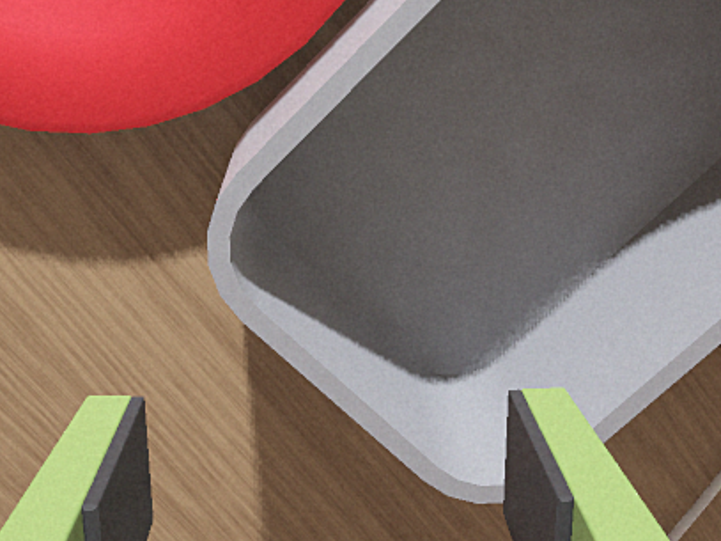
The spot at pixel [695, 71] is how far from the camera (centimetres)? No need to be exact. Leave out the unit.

27

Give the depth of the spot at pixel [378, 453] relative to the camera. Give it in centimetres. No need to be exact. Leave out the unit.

31

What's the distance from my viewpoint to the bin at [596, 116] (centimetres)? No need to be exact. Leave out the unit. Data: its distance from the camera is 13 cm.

13

